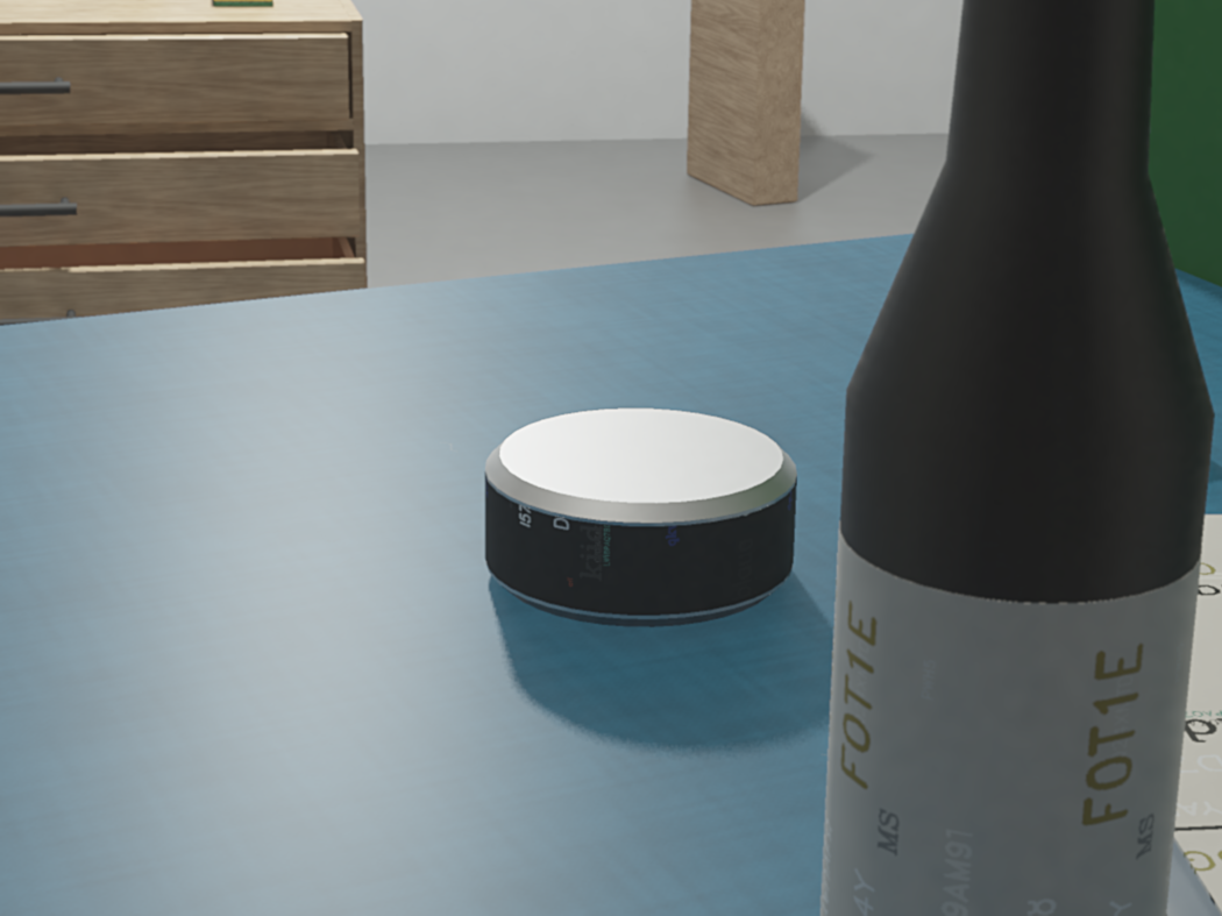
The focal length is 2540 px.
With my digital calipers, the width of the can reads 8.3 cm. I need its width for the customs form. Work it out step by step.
Real size = 8.3 cm (your figure)
So the width is 8.3 cm.
